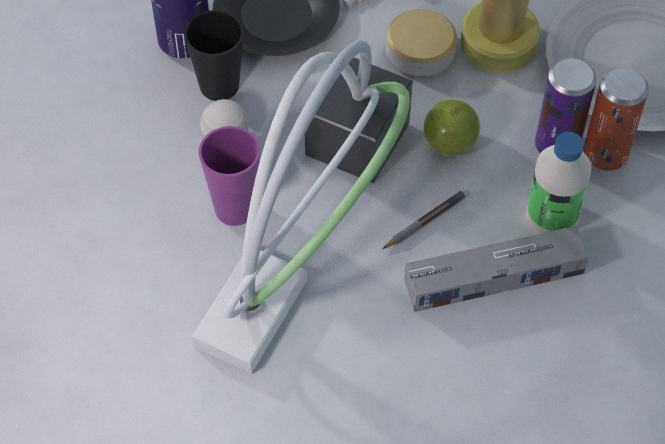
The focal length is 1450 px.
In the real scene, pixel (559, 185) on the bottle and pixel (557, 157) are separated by 0.03 m, point to point.
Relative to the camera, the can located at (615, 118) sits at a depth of 1.6 m.
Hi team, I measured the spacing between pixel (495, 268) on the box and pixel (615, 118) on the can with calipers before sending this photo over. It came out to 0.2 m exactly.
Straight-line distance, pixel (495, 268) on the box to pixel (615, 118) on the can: 0.2 m.
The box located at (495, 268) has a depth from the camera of 1.47 m.
